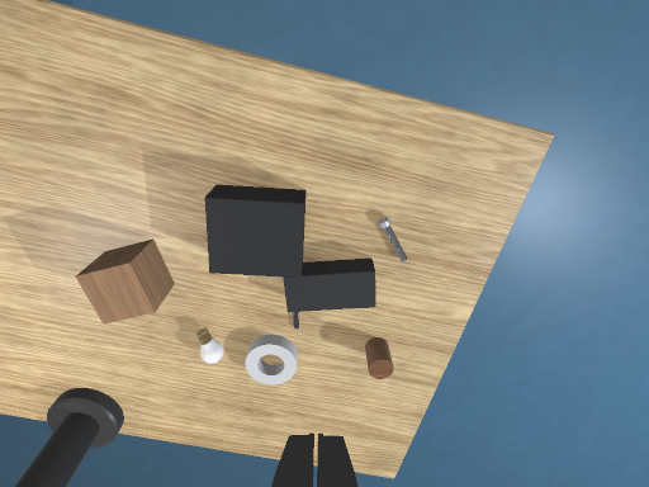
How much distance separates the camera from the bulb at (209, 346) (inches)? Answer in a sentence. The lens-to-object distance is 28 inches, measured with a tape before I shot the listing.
You said it's 28 inches.
